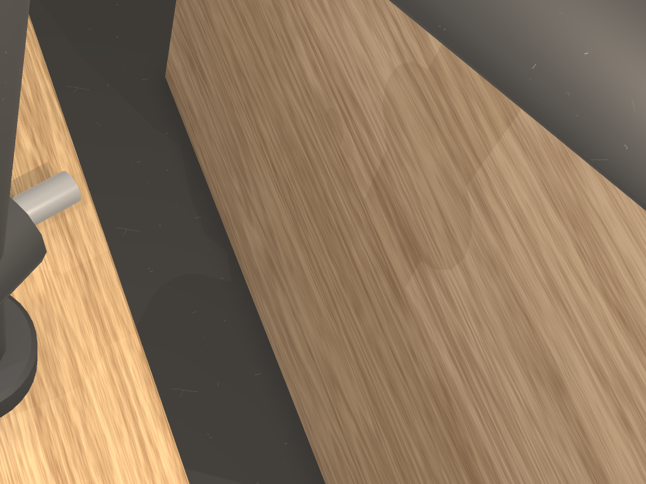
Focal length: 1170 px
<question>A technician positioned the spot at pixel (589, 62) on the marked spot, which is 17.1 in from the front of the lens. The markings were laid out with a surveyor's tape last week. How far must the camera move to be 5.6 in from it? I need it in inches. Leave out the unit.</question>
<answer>11.5</answer>
